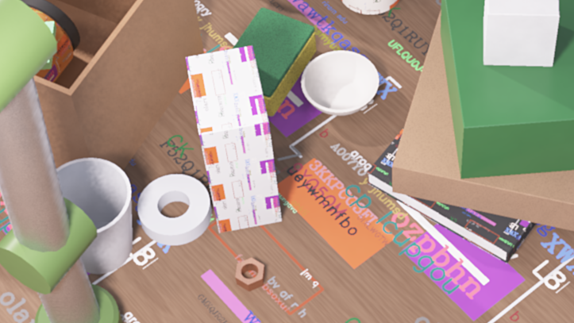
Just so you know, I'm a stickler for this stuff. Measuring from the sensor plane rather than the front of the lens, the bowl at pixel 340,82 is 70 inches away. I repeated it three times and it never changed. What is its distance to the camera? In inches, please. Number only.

70

